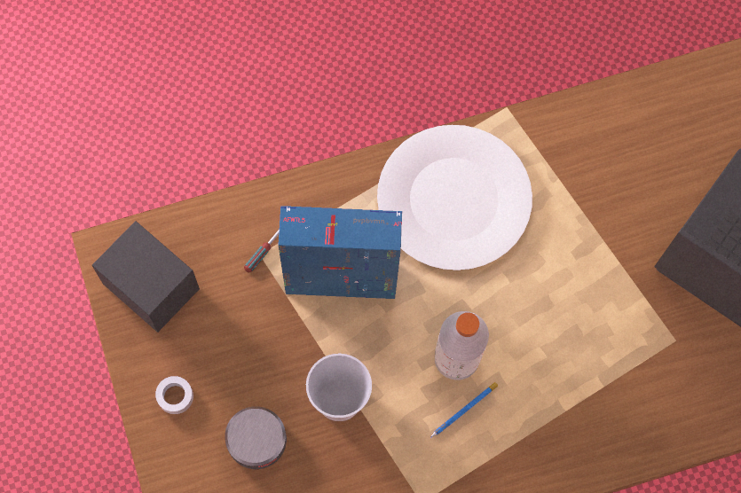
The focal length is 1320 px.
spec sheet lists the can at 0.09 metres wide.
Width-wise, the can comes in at 0.09 metres.
